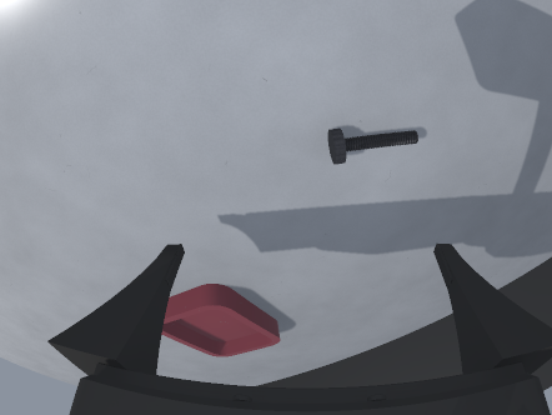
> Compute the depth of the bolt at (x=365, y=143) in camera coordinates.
~11.5 cm.
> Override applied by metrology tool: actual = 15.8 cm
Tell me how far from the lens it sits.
15.8 cm.
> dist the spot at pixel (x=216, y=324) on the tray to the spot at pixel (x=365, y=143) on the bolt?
~25.7 cm.
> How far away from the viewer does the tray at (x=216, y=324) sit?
~31.7 cm.
